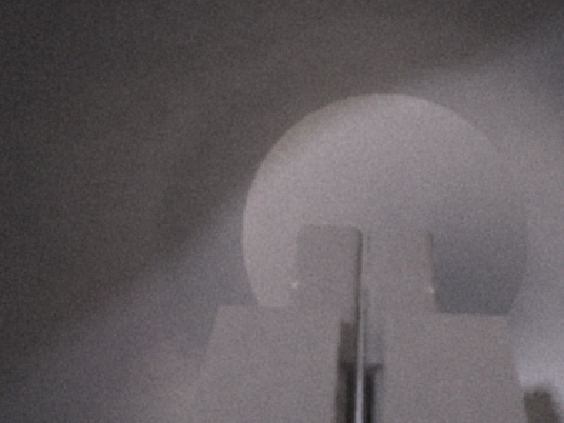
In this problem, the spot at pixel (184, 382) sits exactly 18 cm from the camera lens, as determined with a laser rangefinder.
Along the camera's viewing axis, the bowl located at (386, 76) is 17.3 cm out.
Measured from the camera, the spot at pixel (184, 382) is 18 cm away.
